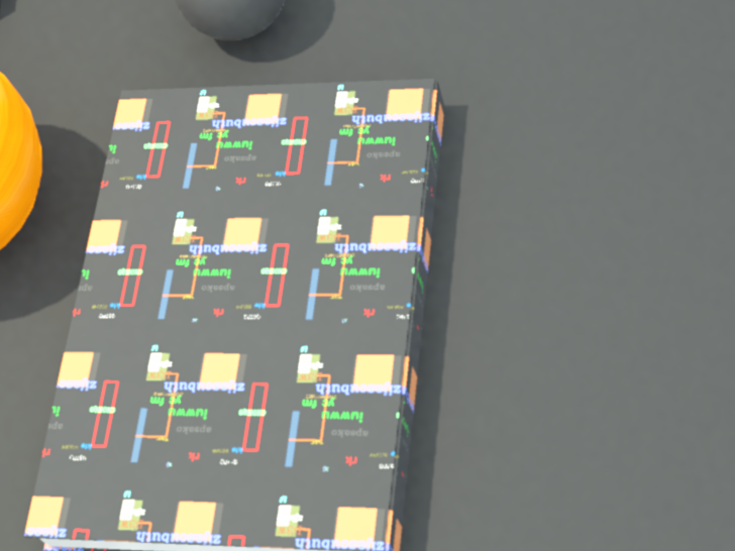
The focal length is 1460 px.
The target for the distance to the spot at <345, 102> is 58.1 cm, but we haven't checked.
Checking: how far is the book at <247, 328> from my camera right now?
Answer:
Around 47.4 cm.
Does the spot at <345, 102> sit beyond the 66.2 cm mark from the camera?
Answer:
Nope.
